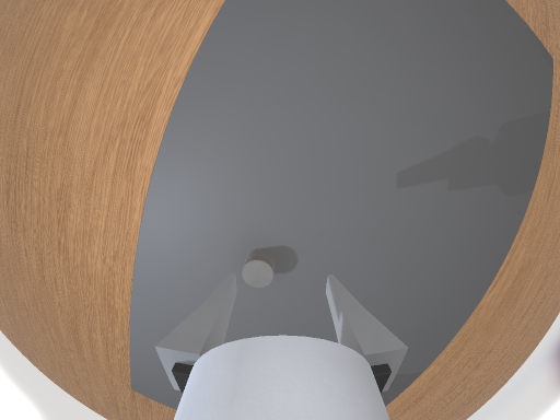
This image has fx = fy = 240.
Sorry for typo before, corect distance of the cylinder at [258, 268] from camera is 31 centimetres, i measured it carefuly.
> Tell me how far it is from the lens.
I'll go with the given 31 centimetres.
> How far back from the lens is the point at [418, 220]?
The camera is 33.1 centimetres from the point at [418, 220].
